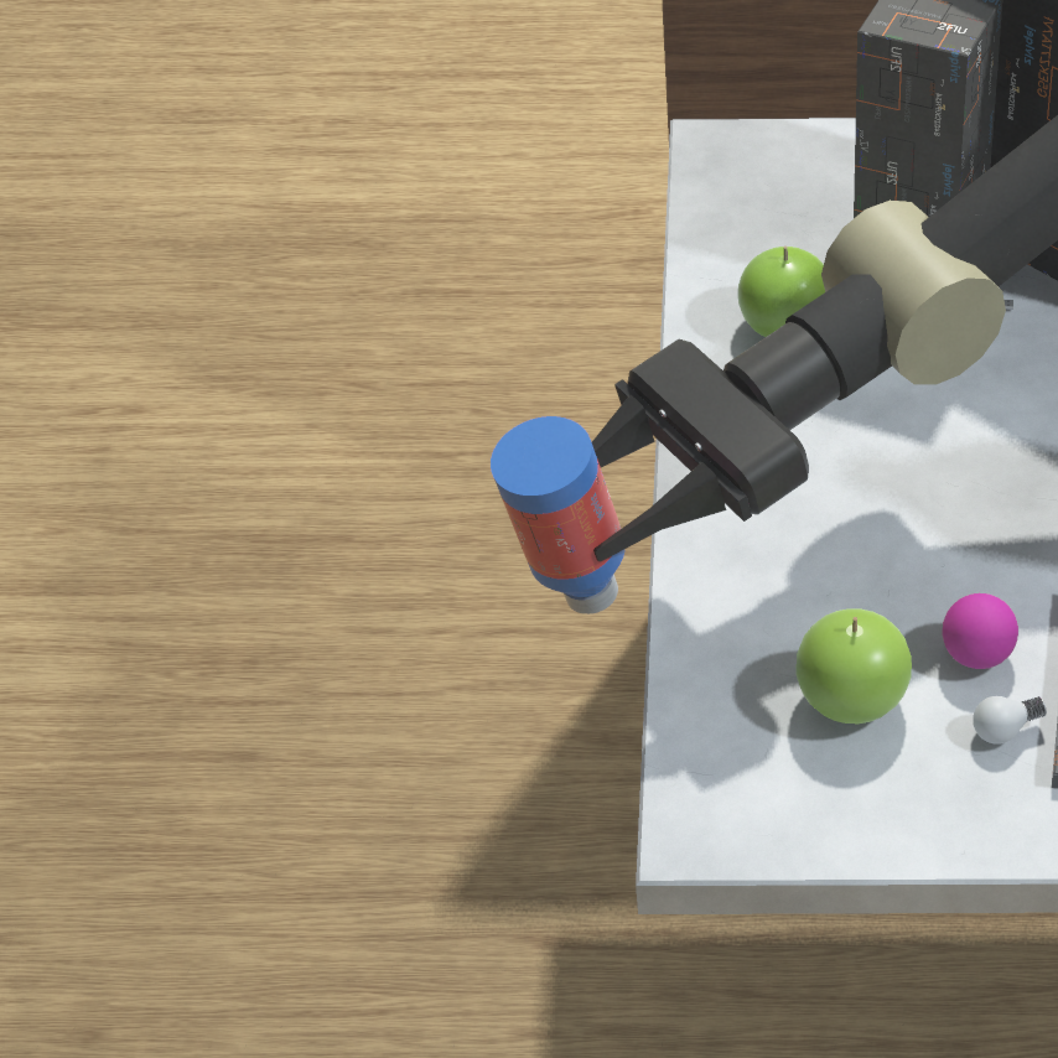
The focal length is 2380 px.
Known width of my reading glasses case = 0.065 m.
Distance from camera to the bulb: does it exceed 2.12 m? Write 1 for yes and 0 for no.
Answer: 0
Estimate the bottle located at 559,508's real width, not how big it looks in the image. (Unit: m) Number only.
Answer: 0.05
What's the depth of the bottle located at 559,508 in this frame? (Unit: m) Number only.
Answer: 1.24
